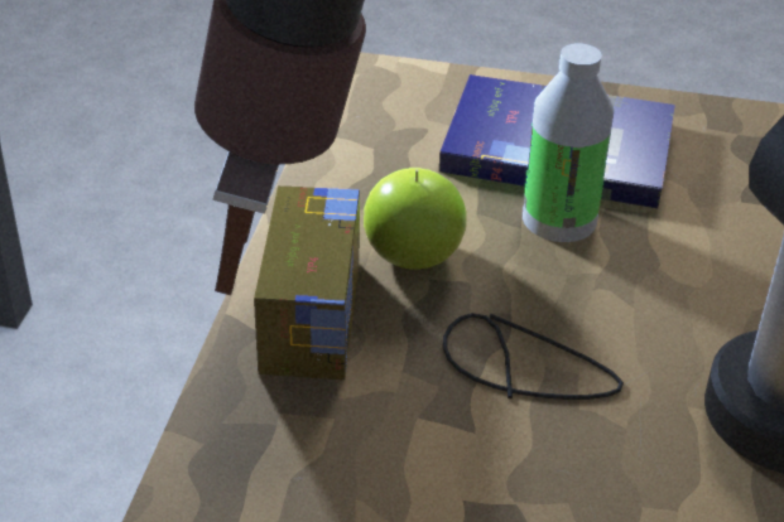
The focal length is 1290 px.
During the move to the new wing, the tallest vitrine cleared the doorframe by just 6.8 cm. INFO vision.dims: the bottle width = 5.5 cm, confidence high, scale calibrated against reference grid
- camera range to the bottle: 94.5 cm.
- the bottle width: 5.5 cm.
